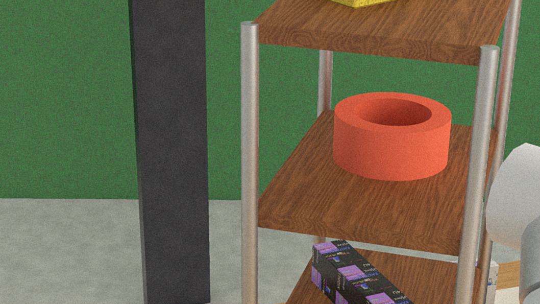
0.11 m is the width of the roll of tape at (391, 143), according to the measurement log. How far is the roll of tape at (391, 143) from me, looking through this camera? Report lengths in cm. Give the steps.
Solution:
Real span ≈ 11.0 cm (as stated)
Opposite edges: (333, 133), (449, 139)
Span in pixels = √((449 − 333)² + (139 − 133)²) = 116 px
Focal length ≈ 1020 px
Depth = focal length × real span / span in pixels = 1020 × 11.0 / 116 = 96.7 cm
